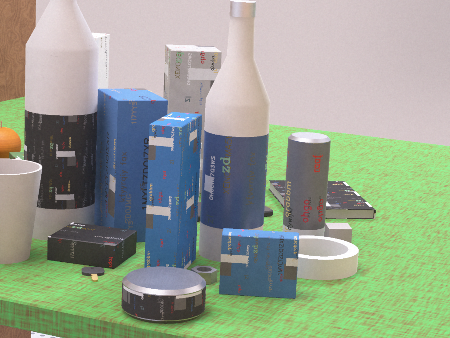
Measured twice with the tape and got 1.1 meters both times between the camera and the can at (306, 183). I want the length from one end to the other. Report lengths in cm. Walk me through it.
Depth = 110.0 cm (from the question)
Edge pixels: (303, 235), (309, 132)
Size in the image = √((309 - 303)² + (235 - 132)²) = 103 px
Focal length ≈ 1150 px
True size = depth · size in the image / focal length = 110.0 · 103 / 1150 = 9.9 cm
